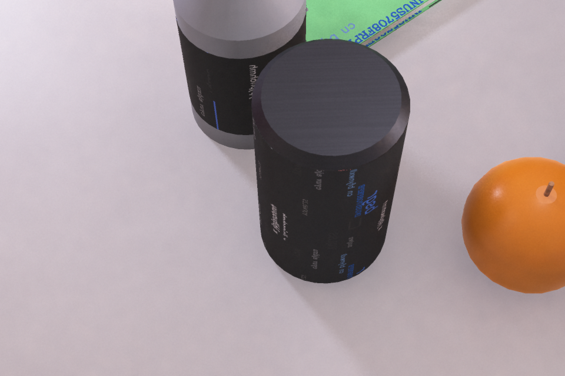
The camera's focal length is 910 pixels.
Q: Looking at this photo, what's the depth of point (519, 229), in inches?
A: approximately 16 inches
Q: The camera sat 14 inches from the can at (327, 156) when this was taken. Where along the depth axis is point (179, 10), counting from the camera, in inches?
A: approximately 17 inches
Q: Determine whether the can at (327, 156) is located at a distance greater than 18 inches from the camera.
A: no
